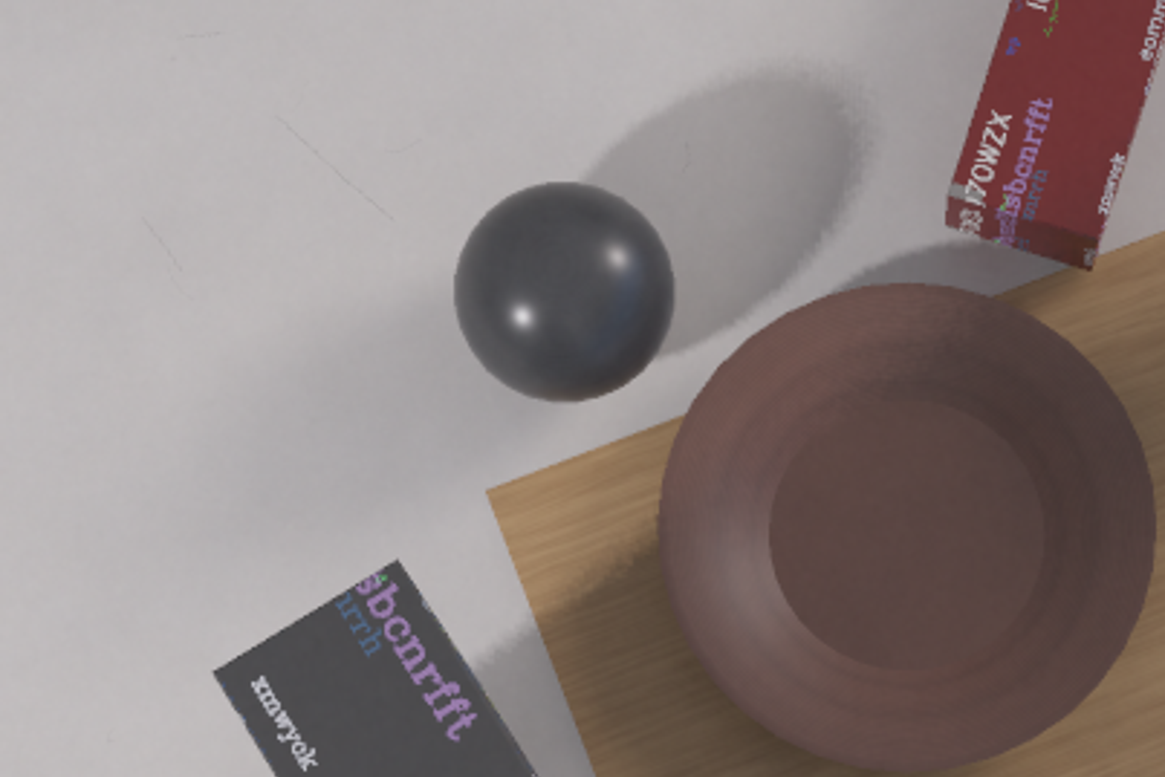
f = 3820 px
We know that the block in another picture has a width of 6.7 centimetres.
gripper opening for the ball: 6.5 centimetres
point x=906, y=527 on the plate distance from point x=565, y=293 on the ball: 13.1 centimetres
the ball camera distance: 111.9 centimetres
